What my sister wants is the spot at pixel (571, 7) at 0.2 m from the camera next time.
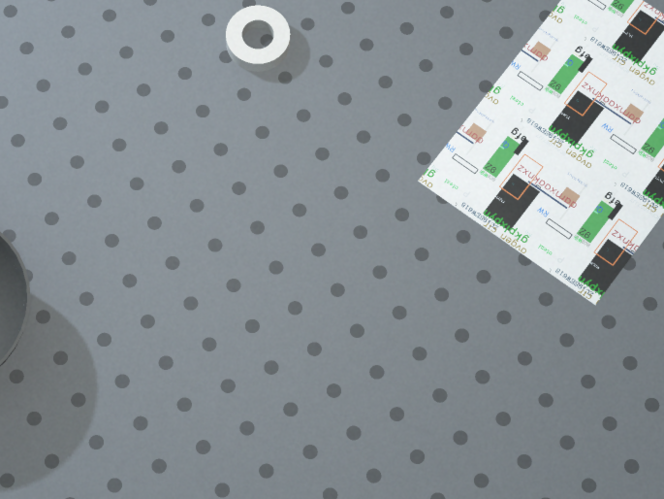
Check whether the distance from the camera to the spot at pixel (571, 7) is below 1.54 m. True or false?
False.
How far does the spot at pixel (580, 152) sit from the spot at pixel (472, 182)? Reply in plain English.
~0.11 m
